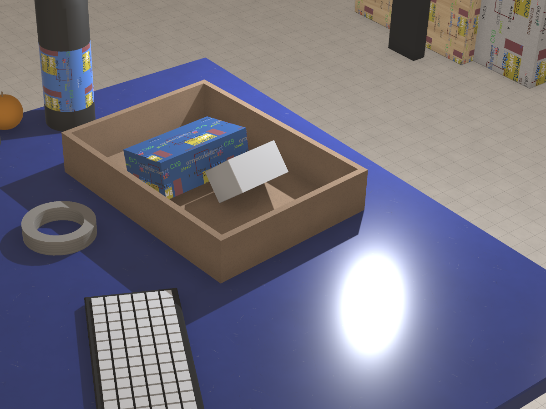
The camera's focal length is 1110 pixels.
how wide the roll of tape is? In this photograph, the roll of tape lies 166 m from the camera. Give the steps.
166 m can't be right, so I'll go by the picture.
Distance ≈ 166.2 cm
Opposite edges: (21, 231), (96, 225)
Span in the image = sqrt((96 - 21)^2 + (231 - 225)^2) = 75 px
Actual span = distance * span in the image / focal length = 166.2 * 75 / 1110 = 11.2 cm
